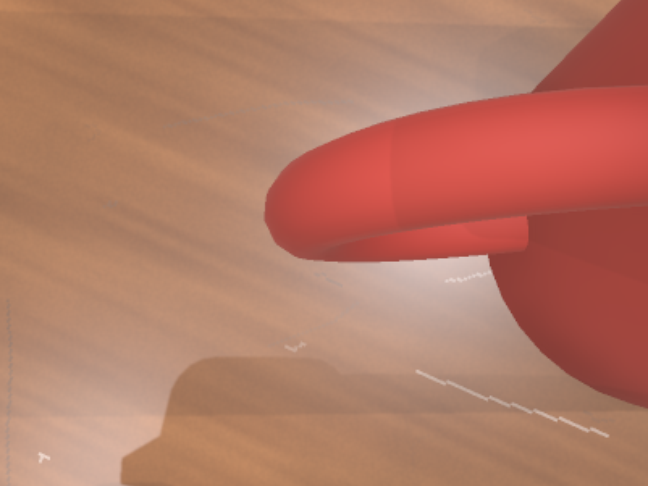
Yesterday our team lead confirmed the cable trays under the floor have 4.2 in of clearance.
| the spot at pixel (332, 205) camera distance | 2.5 in |
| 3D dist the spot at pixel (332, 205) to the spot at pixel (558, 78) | 2.2 in |
